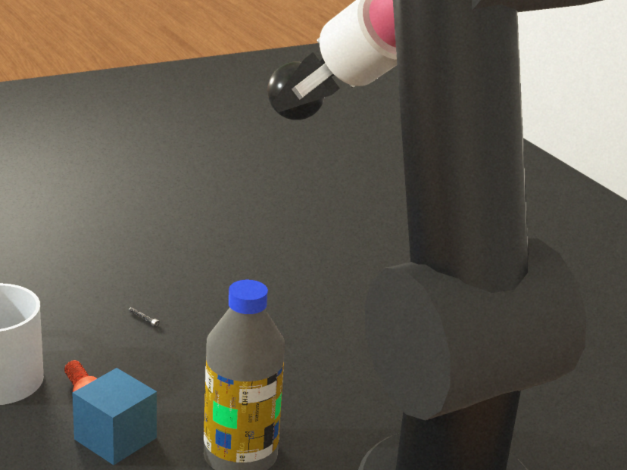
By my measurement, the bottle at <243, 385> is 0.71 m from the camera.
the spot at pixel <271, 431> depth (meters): 0.739
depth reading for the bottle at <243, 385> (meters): 0.71
